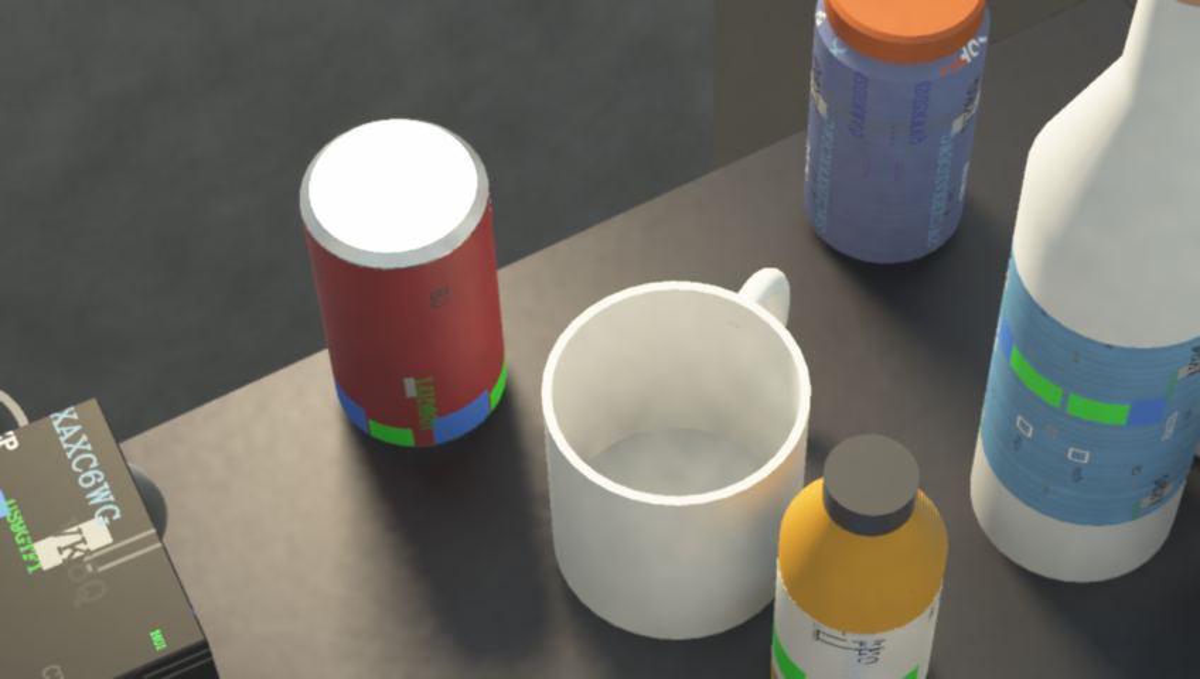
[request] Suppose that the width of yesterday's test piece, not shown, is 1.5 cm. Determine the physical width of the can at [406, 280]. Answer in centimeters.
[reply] I'd estimate 6.4 cm.
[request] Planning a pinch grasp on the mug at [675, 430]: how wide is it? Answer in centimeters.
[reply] roughly 8.9 cm
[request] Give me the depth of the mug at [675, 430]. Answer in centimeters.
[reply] Its depth is about 97.4 cm.
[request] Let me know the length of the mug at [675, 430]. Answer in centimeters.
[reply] 12.9 cm, roughly.
